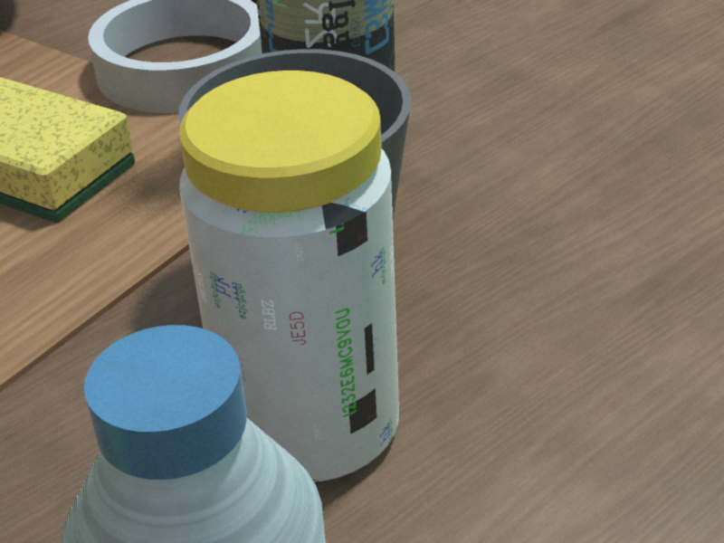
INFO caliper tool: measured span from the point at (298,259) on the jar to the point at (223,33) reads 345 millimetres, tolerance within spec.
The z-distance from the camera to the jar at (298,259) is 332 millimetres.
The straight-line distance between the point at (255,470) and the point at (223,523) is 13 millimetres.
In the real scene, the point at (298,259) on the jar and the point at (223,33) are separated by 345 millimetres, point to point.
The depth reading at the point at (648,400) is 420 millimetres.
